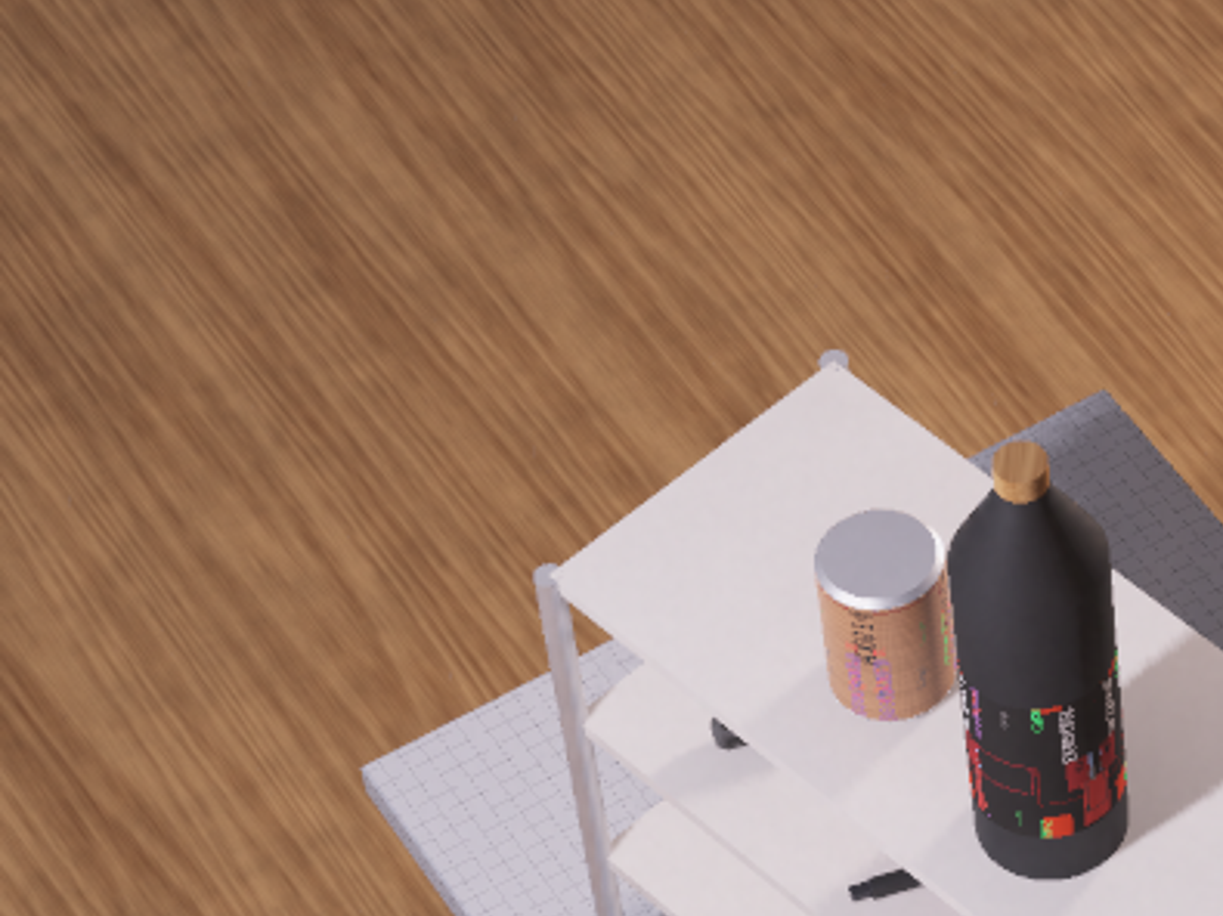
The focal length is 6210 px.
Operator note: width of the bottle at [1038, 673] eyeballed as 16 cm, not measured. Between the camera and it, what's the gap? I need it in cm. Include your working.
Physical size ≈ 8.6 cm
Endpoints: (958, 666), (1116, 654)
Size in the image = √((1116 − 958)² + (666 − 654)²) = 158 px
Depth = focal length × physical size ÷ size in the image = 6210 × 8.6 ÷ 158 = 338.0 cm
